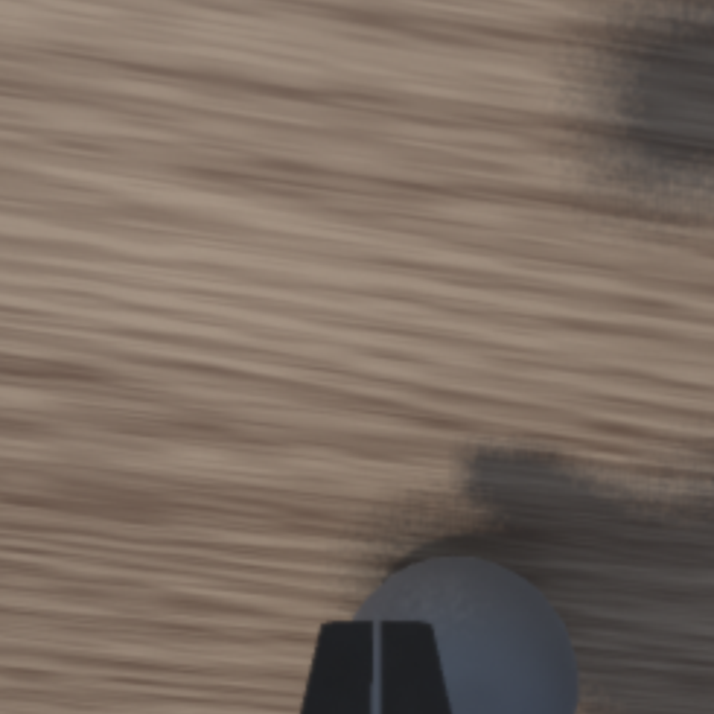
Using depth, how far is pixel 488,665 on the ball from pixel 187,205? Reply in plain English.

As the crow flies, pixel 488,665 on the ball to pixel 187,205 is 9.1 cm.

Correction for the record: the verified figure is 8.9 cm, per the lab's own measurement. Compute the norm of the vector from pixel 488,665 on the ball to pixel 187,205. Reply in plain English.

In the real scene, pixel 488,665 on the ball and pixel 187,205 are separated by 8.9 cm, point to point.

